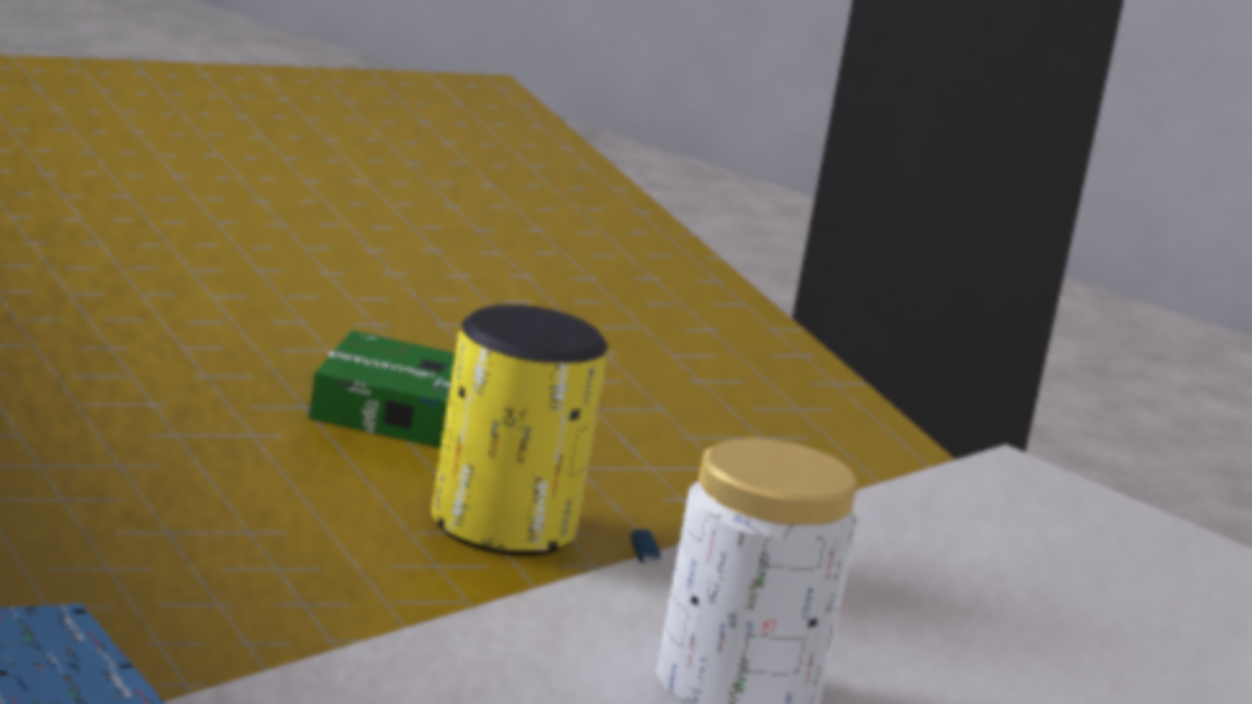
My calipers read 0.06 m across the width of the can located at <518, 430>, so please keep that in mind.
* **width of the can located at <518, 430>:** 0.06 m
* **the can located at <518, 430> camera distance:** 1.71 m
